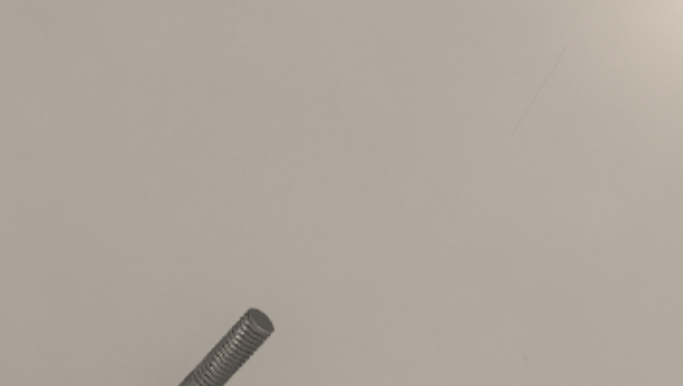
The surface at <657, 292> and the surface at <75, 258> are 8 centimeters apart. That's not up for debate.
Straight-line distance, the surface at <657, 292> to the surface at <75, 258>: 8 centimeters.
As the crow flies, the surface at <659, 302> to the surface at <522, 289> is 1.9 centimeters.
